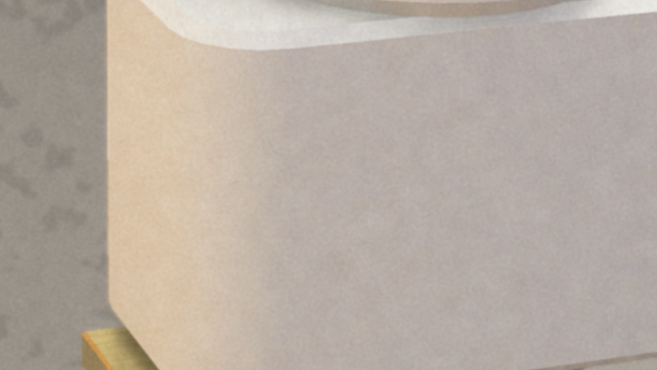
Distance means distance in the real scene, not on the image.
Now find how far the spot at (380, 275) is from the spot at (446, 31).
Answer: 3.6 centimeters.
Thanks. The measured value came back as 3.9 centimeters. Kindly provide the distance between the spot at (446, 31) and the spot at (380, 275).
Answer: 3.9 centimeters.
